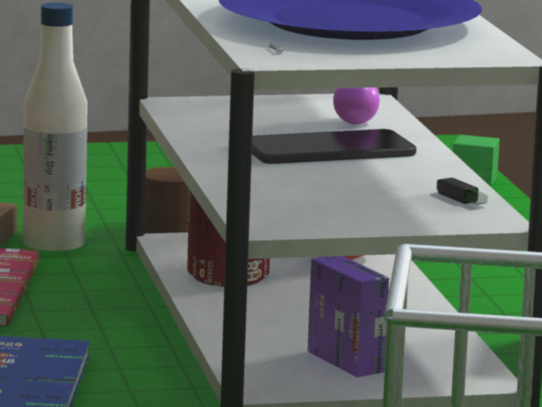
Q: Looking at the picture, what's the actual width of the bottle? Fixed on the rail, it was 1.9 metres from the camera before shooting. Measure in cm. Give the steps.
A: Depth ≈ 190.0 cm (given)
Edge pixels: (23, 126), (87, 127)
Size in the image = sqrt((87 - 23)^2 + (127 - 126)^2) = 64 px
Focal length ≈ 2550 px
Physical size = depth * size in the image / focal length = 190.0 * 64 / 2550 = 4.8 cm
